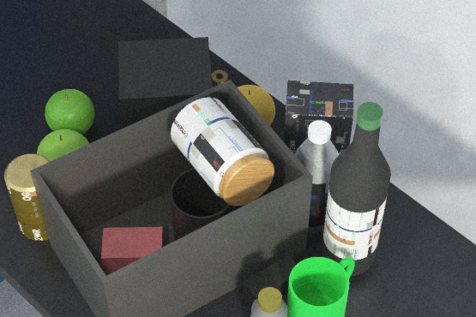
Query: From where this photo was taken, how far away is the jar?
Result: 1.26 m
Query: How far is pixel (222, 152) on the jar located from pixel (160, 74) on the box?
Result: 0.28 m
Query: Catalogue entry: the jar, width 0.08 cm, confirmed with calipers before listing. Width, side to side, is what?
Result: It looks closer to 0.08 m, so I'd double-check that 0.08 cm.
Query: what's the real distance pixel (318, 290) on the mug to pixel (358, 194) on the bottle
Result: 0.18 m
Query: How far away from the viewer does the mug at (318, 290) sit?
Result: 1.36 m
